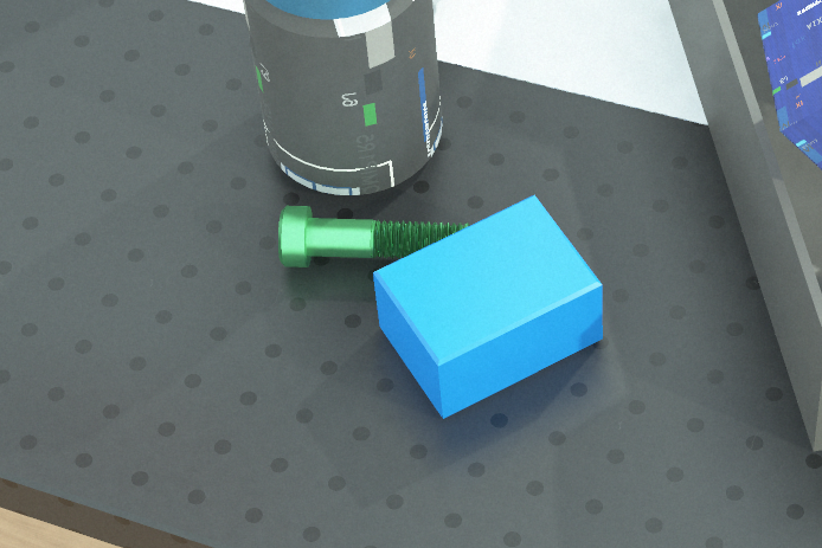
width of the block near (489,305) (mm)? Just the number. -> 81
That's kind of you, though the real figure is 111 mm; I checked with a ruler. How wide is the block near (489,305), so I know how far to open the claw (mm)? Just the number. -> 111
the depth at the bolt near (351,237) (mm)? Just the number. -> 1455
